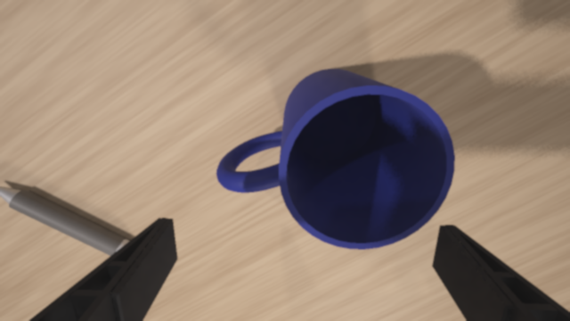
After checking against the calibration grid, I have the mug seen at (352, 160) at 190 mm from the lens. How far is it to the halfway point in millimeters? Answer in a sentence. It works out to 95 mm.
